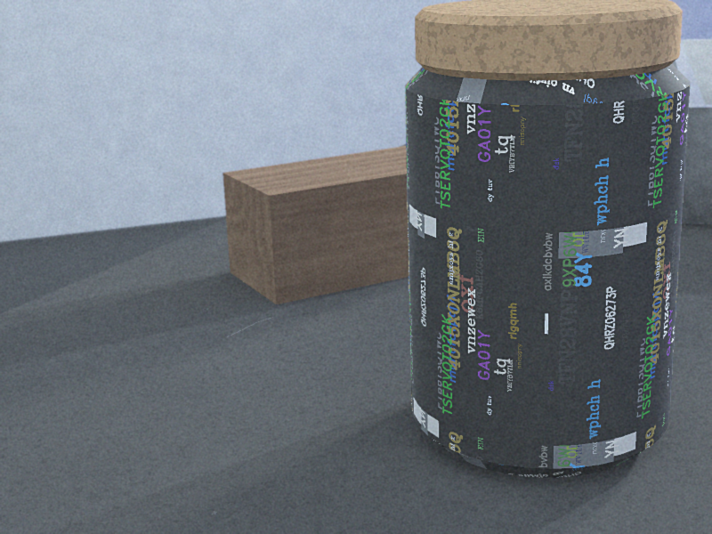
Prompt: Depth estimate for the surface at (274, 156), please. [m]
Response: The surface at (274, 156) sits about 4.1 m away.

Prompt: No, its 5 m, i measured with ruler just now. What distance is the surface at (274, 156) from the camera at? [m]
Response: Depth: 5 m.

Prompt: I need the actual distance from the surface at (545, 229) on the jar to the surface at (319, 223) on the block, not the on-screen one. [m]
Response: Straight line: 0.21 m.

